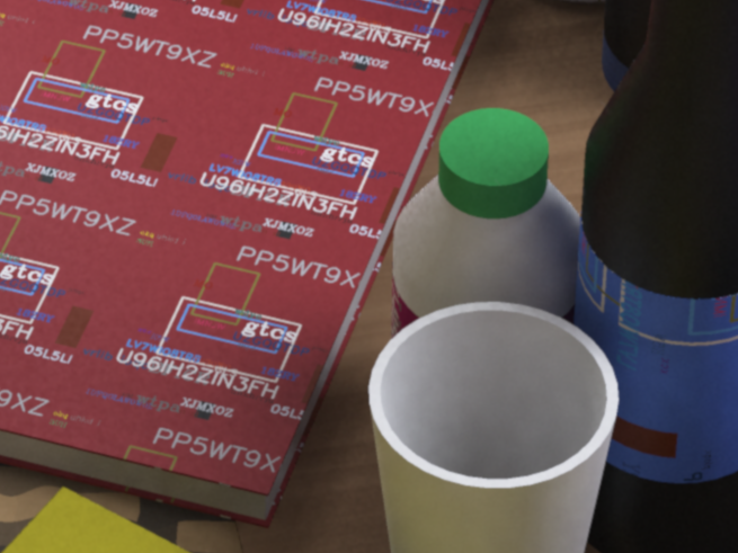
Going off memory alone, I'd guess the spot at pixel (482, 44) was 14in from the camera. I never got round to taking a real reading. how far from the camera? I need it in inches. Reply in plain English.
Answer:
That's 57in.
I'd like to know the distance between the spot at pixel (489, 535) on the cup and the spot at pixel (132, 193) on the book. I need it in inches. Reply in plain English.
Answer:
8.6in or so.
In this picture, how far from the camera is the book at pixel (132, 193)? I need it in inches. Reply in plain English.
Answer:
Approximately 54.4in.
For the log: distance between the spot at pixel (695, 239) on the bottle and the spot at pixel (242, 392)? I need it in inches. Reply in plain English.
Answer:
About 7.1in.
